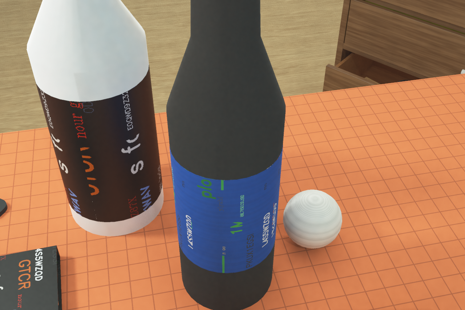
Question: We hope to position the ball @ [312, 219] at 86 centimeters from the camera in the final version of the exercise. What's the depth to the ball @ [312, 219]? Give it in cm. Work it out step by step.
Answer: True span ≈ 3.8 cm
Edge pixels: (286, 205), (338, 232)
Span in the image = √((338 − 286)² + (232 − 205)²) = 59 px
Focal length ≈ 570 px
Depth = focal length × true span ÷ span in the image = 570 × 3.8 ÷ 59 = 36.7 cm
